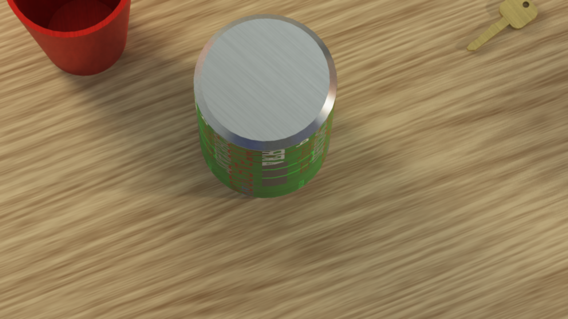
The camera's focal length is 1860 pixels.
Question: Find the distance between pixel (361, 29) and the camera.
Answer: 1078 mm

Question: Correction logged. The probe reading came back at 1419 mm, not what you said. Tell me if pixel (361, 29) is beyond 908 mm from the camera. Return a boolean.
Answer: True

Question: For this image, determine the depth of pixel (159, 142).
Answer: 1394 mm

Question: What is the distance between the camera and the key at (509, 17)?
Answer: 1418 mm

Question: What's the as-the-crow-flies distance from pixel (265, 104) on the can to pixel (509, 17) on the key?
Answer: 259 mm

